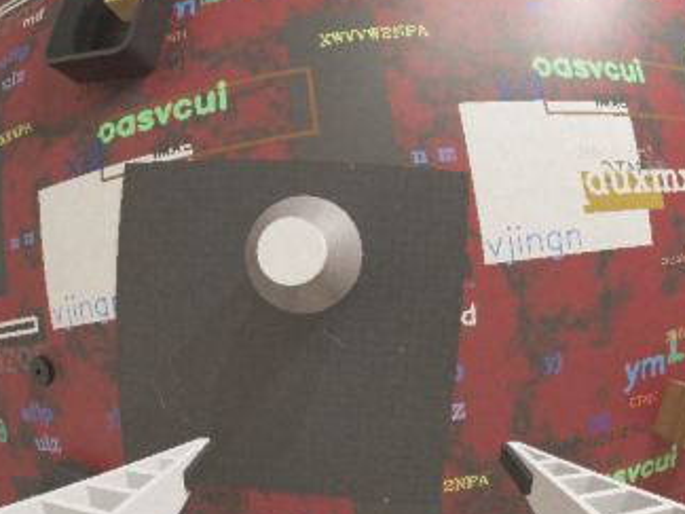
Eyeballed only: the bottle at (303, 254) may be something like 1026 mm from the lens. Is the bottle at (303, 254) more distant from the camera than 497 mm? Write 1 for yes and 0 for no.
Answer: 0
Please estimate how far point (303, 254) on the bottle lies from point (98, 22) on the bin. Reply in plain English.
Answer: The Euclidean distance from point (303, 254) on the bottle to point (98, 22) on the bin measures 361 mm.
